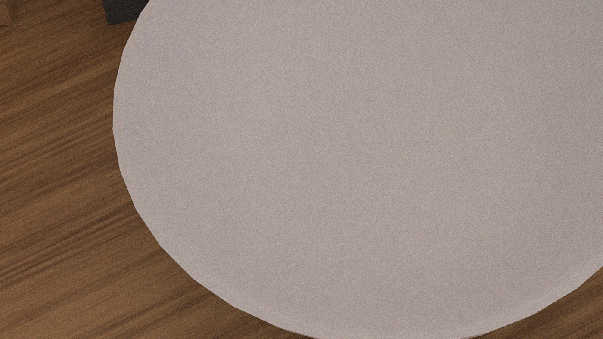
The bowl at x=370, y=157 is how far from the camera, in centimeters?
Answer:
Depth: 53.9 centimetres.
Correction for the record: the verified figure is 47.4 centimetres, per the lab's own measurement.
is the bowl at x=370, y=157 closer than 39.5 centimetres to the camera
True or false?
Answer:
False.
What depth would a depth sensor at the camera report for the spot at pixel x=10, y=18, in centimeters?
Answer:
That's 50.3 centimetres.
